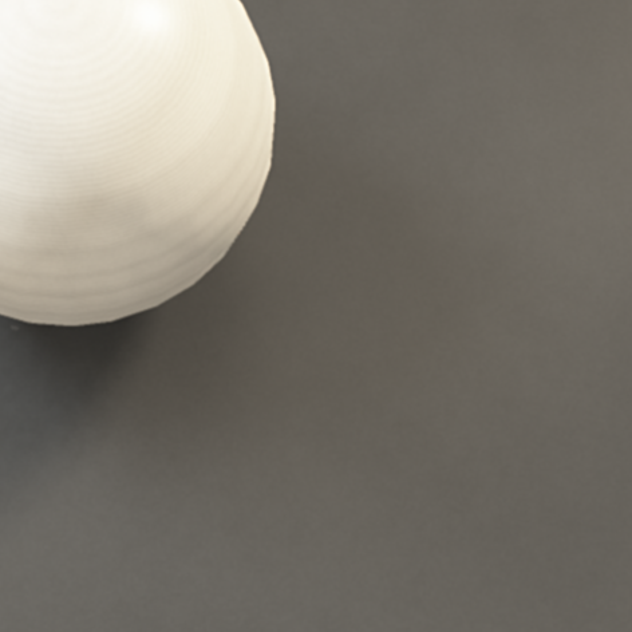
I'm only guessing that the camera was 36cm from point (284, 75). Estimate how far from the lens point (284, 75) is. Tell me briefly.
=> 46.4cm, roughly.
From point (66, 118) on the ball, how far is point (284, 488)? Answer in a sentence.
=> That's roughly 7.7cm.
